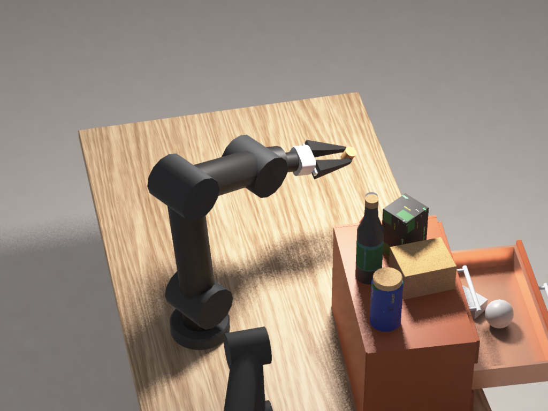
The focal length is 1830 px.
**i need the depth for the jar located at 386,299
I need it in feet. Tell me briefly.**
The camera sees the jar located at 386,299 at a depth of 13 ft.

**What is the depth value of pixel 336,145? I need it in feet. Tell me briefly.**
In camera coordinates, pixel 336,145 has a depth of 14.7 ft.

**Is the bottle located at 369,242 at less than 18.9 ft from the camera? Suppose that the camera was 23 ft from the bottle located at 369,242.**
No.

